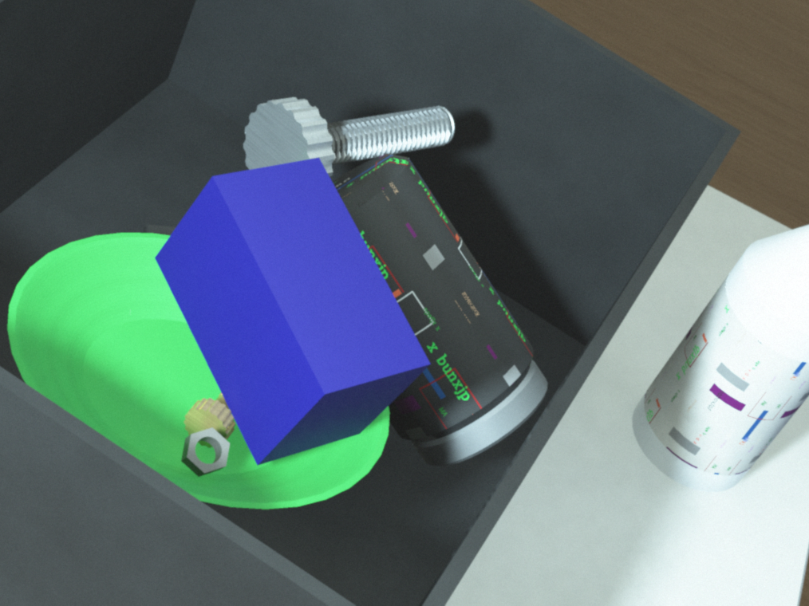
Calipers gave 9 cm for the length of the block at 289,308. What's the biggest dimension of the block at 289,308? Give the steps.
Real size ≈ 9.0 cm (your figure)
There's nothing to calculate: the length is 9.0 cm.
